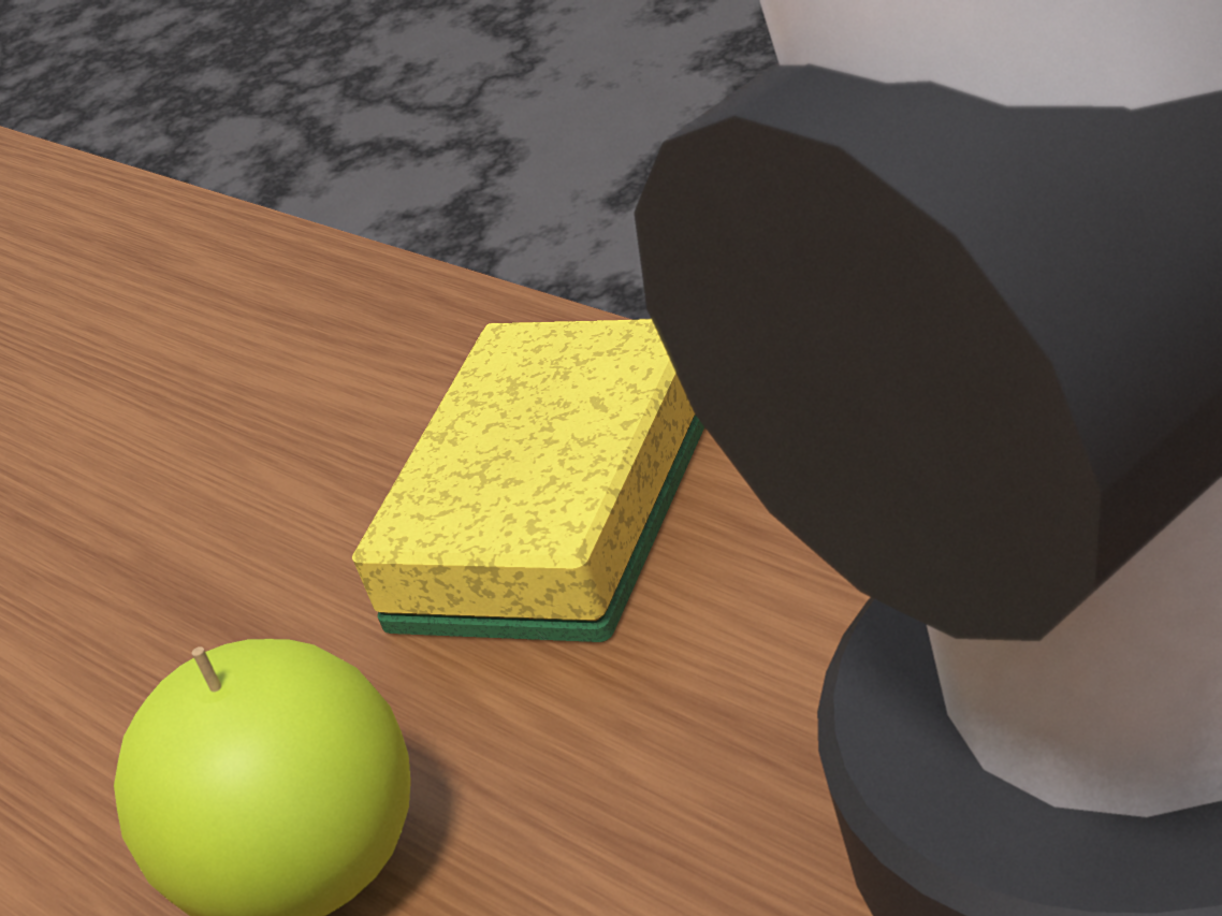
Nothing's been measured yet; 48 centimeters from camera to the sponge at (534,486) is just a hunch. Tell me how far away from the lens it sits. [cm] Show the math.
Real size ≈ 6.4 cm
Opposite edges: (423, 433), (655, 536)
Size in pixels = √((655 - 423)² + (536 - 433)²) = 254 px
Focal length ≈ 2250 px
Distance from the camera = focal length · real size / size in pixels = 2250 · 6.4 / 254 = 56.7 cm
